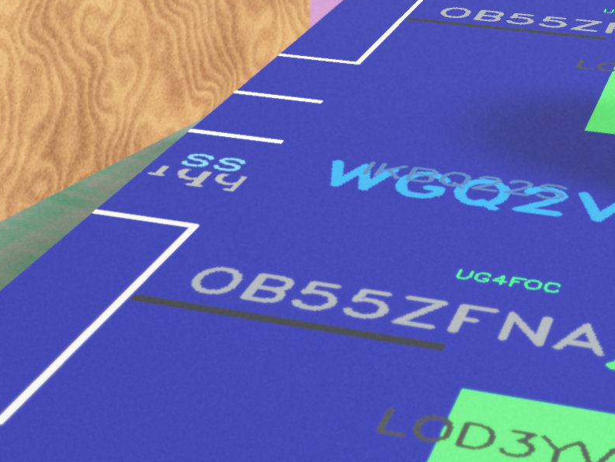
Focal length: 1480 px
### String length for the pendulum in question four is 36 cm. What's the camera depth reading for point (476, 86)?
21 cm

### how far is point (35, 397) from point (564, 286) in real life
5.5 cm

